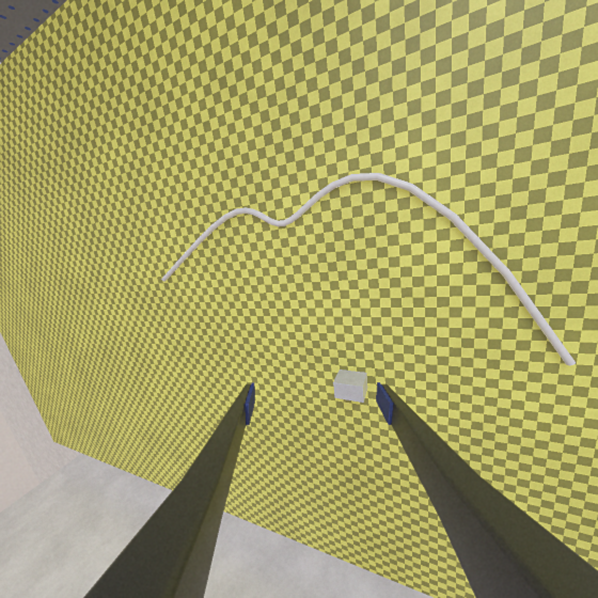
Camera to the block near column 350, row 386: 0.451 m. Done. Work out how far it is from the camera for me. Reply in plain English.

0.451 m.

